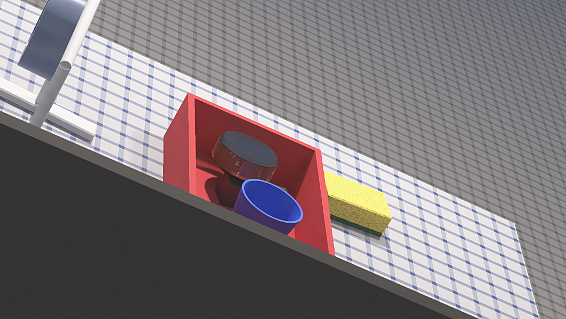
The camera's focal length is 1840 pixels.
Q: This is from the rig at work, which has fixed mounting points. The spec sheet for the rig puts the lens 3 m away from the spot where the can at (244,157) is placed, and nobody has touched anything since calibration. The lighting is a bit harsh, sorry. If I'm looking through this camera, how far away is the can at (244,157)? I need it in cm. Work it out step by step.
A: Depth ≈ 300.0 cm (your figure)
Answer: 300.0 cm
